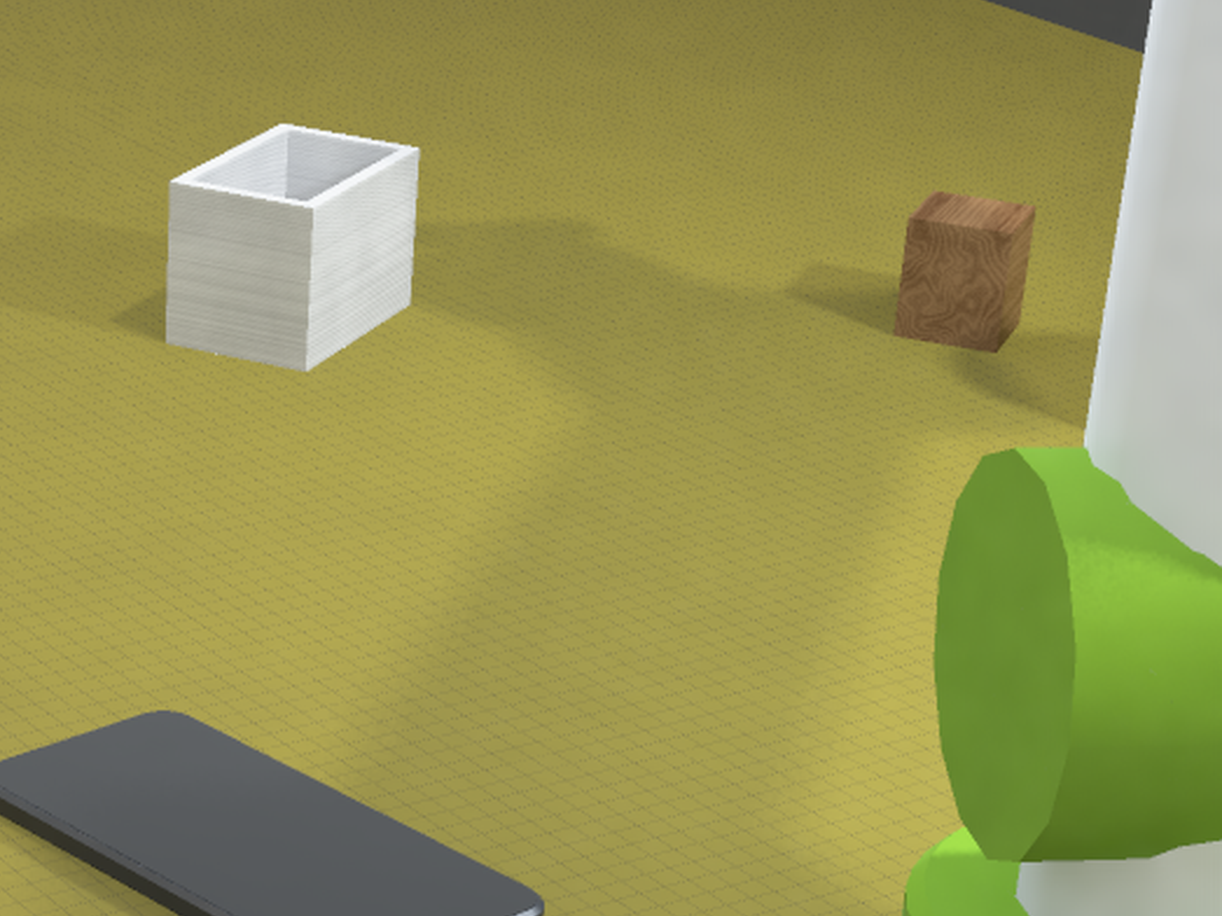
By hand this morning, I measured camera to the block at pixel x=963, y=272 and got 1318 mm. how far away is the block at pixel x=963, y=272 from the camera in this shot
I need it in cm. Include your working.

Depth ≈ 131.8 cm, as given
So the depth is 131.8 cm.
